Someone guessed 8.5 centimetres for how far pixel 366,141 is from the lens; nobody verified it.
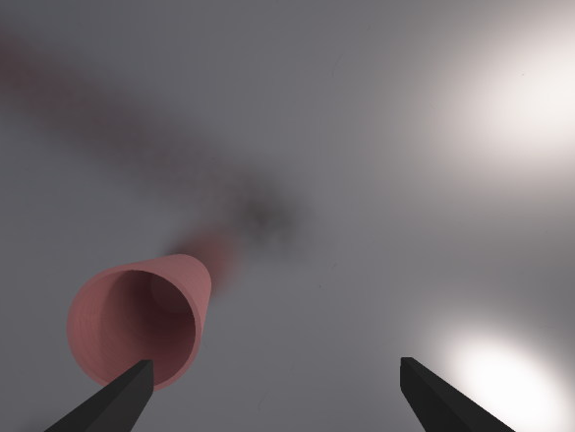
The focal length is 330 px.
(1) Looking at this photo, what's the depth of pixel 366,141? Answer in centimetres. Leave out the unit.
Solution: 26.5
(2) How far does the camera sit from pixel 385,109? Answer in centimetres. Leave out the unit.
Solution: 26.5
